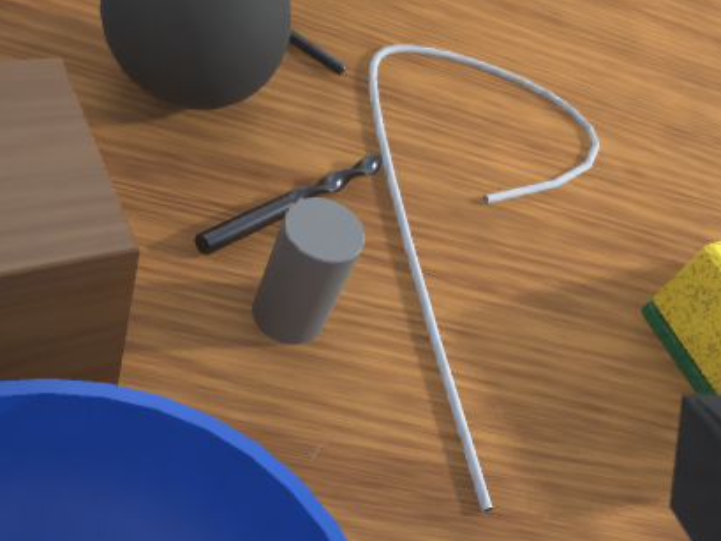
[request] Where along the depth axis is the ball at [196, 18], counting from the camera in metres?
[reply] 0.22
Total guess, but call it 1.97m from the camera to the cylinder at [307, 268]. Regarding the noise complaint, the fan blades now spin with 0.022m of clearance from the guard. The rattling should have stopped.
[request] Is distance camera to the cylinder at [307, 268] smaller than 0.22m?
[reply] yes
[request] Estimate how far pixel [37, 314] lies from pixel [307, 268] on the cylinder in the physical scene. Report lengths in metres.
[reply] 0.06
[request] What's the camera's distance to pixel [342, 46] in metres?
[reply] 0.31
